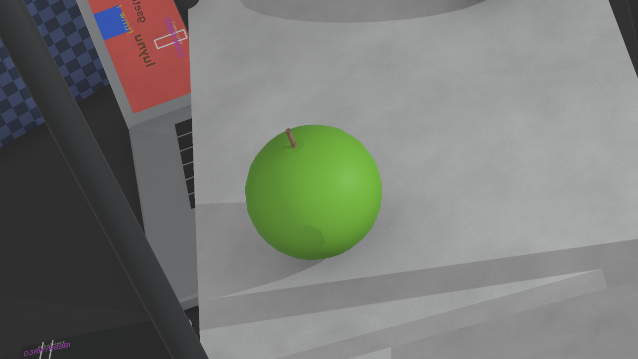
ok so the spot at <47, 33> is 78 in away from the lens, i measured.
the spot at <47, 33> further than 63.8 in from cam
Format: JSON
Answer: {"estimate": true}
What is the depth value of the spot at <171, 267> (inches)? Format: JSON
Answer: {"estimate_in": 68.8}
